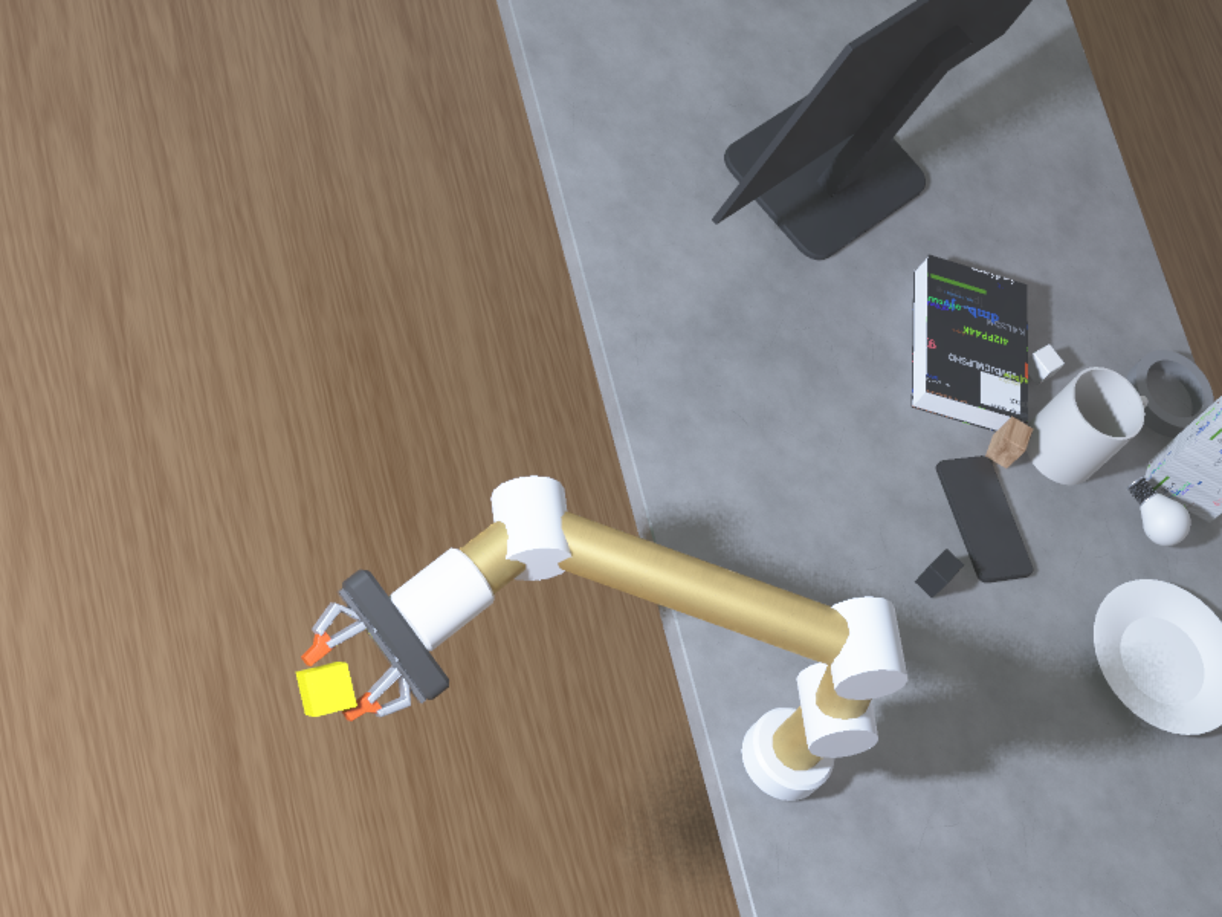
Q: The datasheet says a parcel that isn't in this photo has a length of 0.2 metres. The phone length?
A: Somewhere around 0.15 metres.
